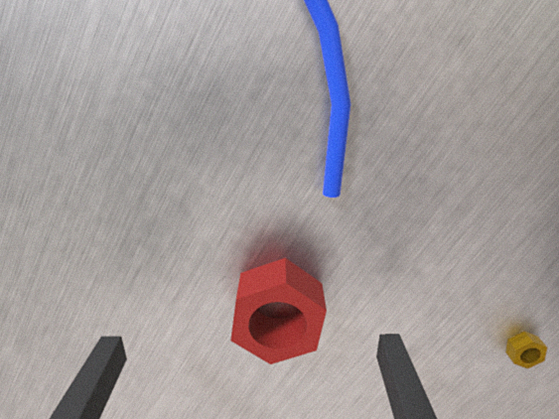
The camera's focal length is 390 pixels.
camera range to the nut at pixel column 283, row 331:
15 cm
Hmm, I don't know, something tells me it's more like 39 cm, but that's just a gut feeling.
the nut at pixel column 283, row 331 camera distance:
15 cm
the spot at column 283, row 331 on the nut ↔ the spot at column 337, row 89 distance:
9 cm
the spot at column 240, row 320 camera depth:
14 cm
